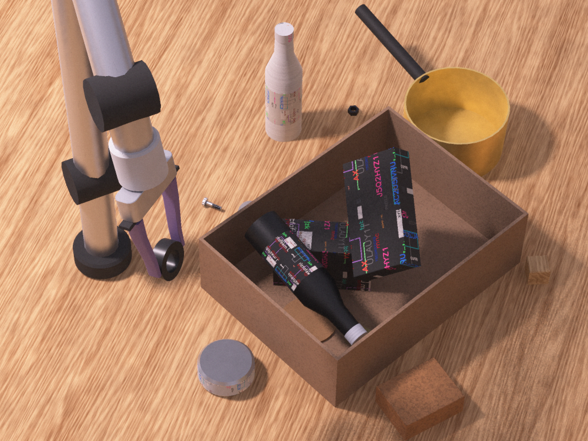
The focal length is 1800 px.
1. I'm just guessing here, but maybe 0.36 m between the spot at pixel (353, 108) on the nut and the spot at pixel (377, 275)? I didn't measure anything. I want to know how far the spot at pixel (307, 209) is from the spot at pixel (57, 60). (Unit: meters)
0.54 m
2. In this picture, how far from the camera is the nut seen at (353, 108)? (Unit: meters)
3.01 m
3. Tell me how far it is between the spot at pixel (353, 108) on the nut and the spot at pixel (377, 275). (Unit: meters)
0.44 m
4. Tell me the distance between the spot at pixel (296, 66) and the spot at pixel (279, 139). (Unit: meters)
0.16 m
